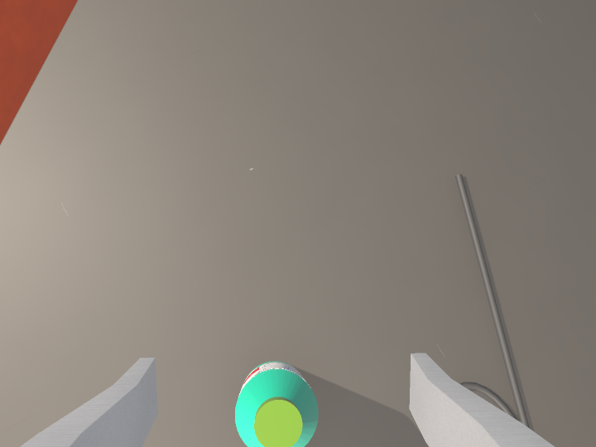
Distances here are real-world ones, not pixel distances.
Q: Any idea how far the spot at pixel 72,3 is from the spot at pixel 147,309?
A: ~61.3 cm
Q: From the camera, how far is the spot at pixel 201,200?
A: ~46.5 cm
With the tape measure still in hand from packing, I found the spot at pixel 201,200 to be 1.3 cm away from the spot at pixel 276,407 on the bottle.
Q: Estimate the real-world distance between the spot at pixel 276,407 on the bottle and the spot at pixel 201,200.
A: It looks closer to 22.4 cm, so I'd double-check that 1.3 cm.
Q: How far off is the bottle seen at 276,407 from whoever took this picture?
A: ~30.5 cm
